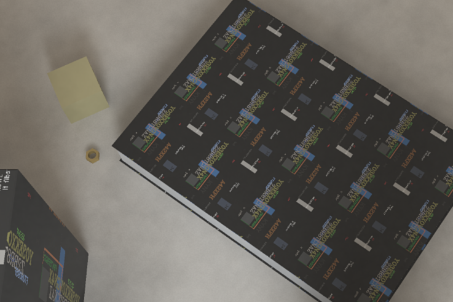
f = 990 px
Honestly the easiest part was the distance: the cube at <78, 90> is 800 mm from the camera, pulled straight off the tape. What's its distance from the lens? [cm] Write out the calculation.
Distance = 80.0 cm (given)
Answer: 80.0 cm
